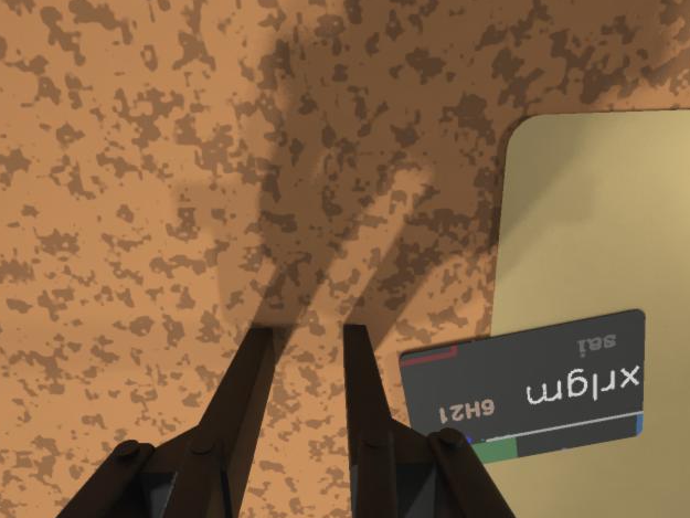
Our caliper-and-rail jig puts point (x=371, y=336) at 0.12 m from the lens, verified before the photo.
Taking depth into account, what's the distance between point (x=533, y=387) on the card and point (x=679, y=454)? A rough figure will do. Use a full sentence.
Point (x=533, y=387) on the card and point (x=679, y=454) are 0.06 m apart.
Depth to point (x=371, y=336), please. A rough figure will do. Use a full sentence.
The distance from the camera to point (x=371, y=336) is 0.12 m.
